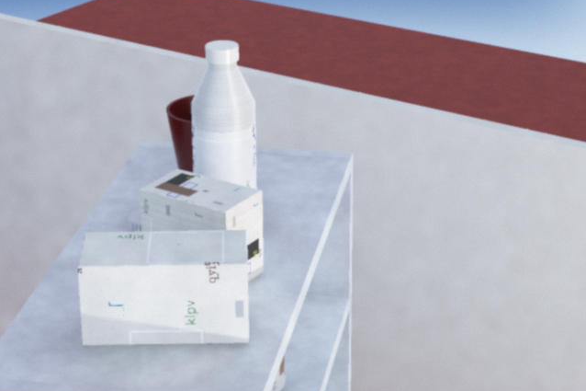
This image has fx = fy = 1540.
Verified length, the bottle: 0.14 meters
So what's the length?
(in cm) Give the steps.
True span: about 14.0 cm (given)
Answer: 14.0 cm
